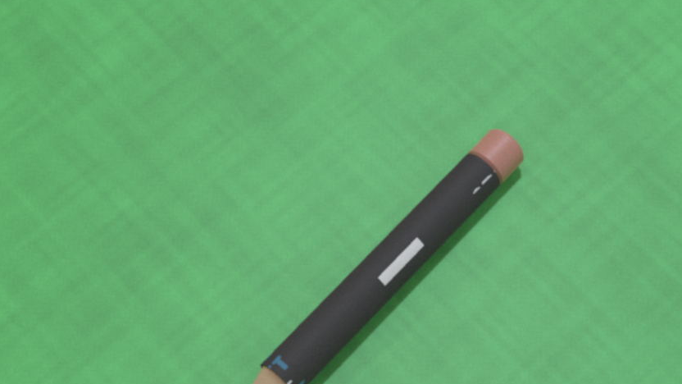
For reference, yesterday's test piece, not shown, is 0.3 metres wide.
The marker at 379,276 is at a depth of 0.398 metres.
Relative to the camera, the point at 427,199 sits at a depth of 0.408 metres.
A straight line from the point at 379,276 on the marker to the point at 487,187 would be 0.039 metres long.
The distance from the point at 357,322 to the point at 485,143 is 0.06 metres.
